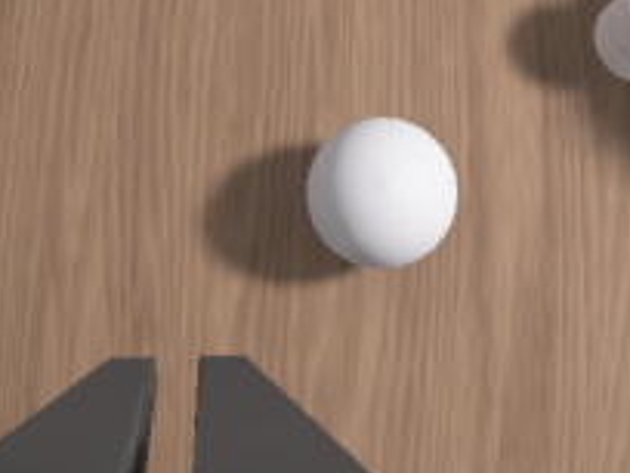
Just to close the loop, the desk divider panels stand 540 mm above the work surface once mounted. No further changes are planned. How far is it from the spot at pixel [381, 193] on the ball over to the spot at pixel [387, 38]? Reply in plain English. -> I'd say 66 mm.
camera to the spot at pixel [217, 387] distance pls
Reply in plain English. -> It's roughly 101 mm from the lens.
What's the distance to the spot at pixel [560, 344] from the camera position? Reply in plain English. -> Looks like 213 mm.
